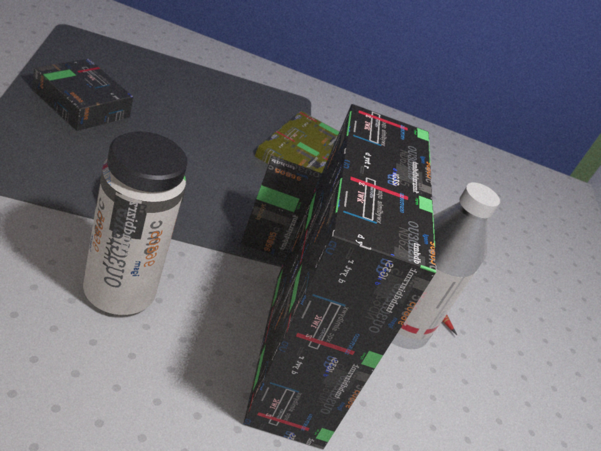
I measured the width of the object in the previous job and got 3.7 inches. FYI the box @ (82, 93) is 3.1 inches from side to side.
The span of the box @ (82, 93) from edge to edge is 3.1 inches.
